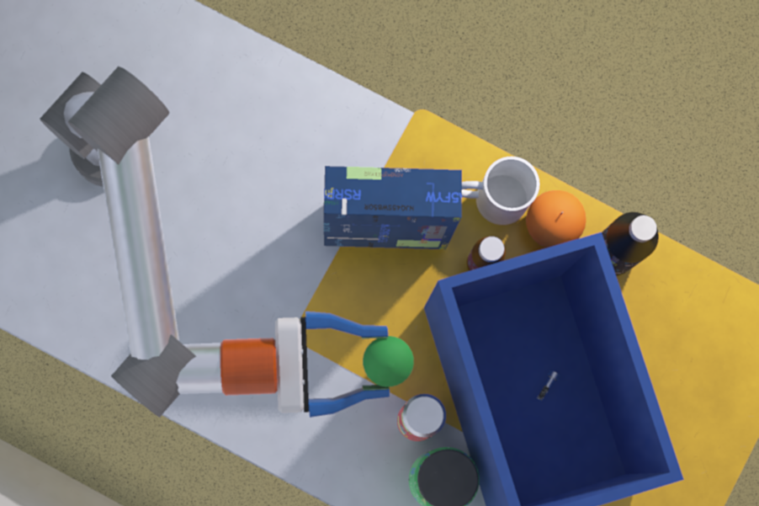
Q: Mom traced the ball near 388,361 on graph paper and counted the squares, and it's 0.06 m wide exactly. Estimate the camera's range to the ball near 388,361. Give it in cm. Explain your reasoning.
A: True span = 6.0 cm, as given
Opposite edges: (364, 366), (412, 356)
Span in pixels = sqrt((412 - 364)**2 + (366 - 356)**2) = 49 px
Focal length ~ 1260 px
Depth = focal length * true span / span in pixels = 1260 * 6.0 / 49 = 154.3 cm
